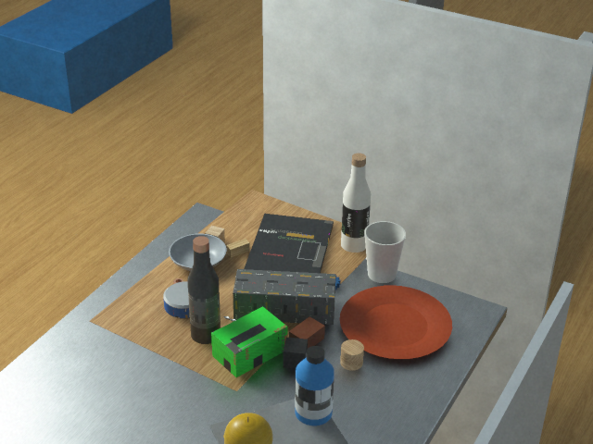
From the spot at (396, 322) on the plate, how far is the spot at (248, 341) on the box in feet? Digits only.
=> 1.1
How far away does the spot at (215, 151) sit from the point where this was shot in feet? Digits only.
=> 13.9
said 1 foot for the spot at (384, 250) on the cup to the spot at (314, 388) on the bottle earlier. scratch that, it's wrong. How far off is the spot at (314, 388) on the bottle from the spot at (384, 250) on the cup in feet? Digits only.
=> 1.7
